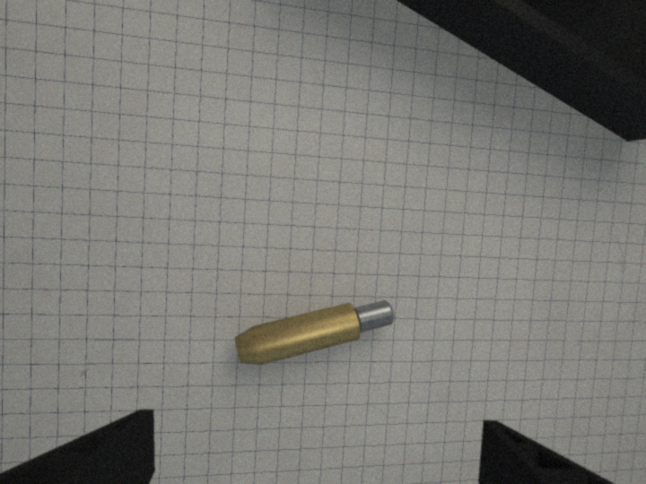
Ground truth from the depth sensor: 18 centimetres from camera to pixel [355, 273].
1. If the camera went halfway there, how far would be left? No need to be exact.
Going by the figure you gave, it's 9 centimetres.
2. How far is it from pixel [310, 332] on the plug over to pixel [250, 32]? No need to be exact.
It comes to 10 centimetres.
